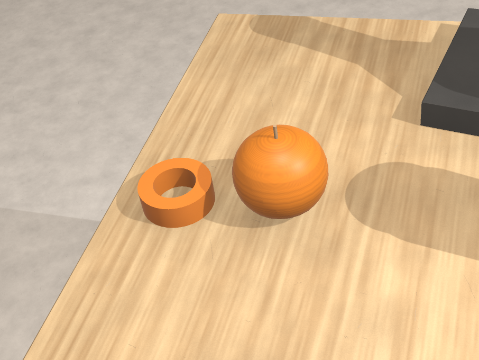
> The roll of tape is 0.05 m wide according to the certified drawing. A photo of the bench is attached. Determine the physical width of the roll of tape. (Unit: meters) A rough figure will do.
0.05 m
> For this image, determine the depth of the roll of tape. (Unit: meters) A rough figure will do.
0.49 m
